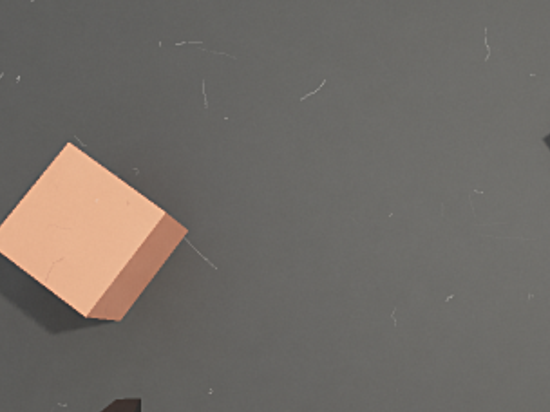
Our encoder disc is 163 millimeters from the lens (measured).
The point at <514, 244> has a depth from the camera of 252 millimeters.
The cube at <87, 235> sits 226 millimeters from the camera.
